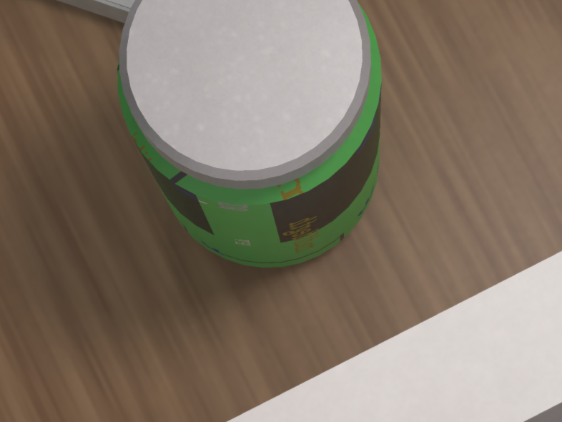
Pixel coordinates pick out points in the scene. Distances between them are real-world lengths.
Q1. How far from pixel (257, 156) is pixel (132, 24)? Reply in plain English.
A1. Taking depth into account, pixel (132, 24) and pixel (257, 156) are 4.3 centimetres apart.

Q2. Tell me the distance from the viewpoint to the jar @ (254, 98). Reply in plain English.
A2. The jar @ (254, 98) is at a depth of 48.3 centimetres.

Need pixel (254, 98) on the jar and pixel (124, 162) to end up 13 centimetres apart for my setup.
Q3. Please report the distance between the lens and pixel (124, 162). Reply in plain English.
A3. Along the camera's viewing axis, pixel (124, 162) is 61.7 centimetres out.

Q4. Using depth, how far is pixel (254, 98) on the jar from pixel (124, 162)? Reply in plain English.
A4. The direct distance between pixel (254, 98) on the jar and pixel (124, 162) works out to 14 centimetres.

